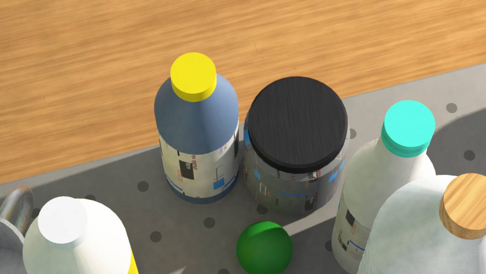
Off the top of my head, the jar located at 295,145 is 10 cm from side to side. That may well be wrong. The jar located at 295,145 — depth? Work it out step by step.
Real span ≈ 7.6 cm
Edge pixels: (243, 145), (348, 145)
Span in the image = 348 − 243 = 105 px
Focal length ≈ 1160 px
Distance = focal length × real span ÷ span in the image = 1160 × 7.6 ÷ 105 = 84.0 cm
